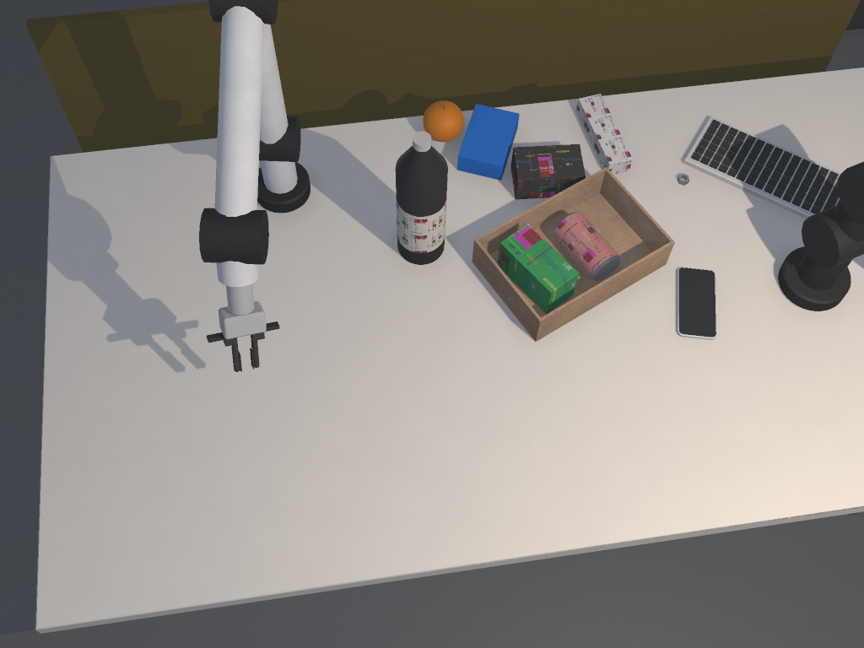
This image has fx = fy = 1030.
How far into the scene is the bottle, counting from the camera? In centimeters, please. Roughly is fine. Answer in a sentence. Its depth is about 172 centimetres.
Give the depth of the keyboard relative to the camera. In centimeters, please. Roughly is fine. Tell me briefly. Close to 200 centimetres.
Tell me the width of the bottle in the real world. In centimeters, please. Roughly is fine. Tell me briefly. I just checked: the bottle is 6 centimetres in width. 6 centimetres
